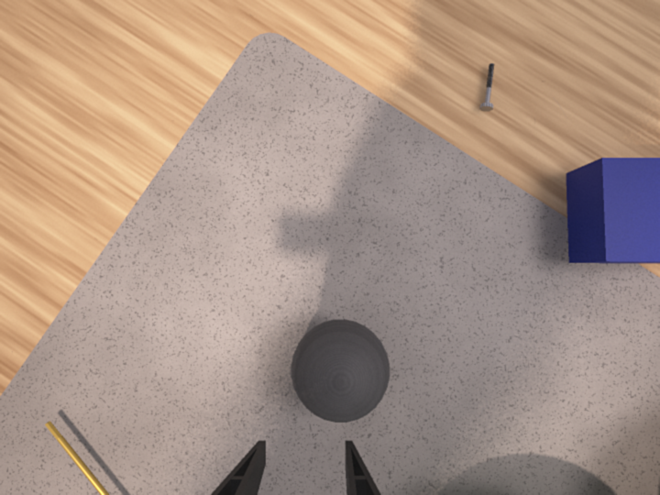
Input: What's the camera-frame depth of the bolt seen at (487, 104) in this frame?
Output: 220 mm
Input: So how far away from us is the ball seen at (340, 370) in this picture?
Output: 172 mm
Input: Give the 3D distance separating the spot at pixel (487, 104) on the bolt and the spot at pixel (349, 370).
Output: 160 mm
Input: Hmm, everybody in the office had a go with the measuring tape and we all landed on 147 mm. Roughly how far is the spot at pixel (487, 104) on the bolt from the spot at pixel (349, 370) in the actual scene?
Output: 147 mm
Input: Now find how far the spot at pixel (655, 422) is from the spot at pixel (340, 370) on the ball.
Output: 165 mm
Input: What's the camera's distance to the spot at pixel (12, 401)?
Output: 202 mm
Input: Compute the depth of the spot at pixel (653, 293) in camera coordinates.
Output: 202 mm
